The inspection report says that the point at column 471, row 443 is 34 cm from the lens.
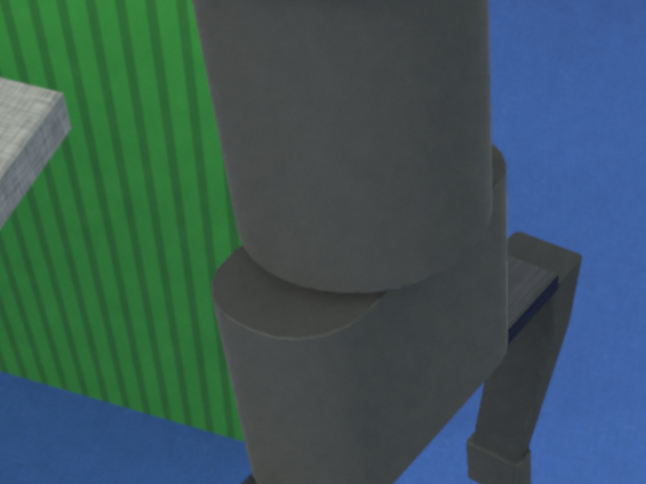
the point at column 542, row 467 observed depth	151 cm.
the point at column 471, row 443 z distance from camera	34 cm.
